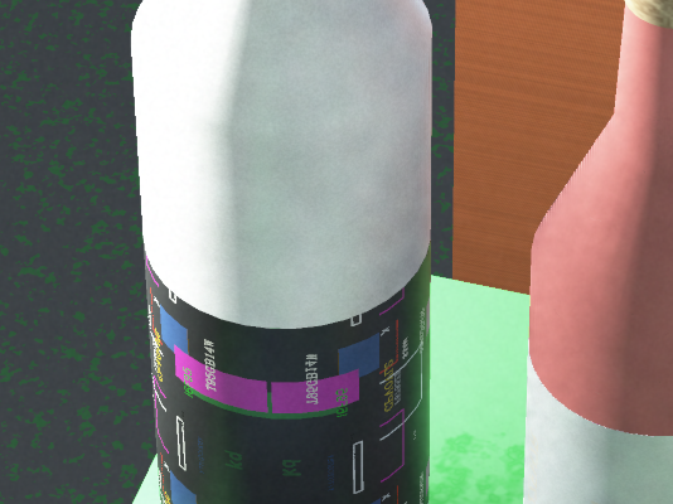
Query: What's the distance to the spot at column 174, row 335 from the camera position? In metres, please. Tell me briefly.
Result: 1.153 meters, roughly.
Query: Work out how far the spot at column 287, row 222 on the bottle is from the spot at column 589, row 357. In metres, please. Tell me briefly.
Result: Roughly 0.096 meters.
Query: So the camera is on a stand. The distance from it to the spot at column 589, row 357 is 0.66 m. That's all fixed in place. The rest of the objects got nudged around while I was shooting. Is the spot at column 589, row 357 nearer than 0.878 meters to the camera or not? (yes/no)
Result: yes
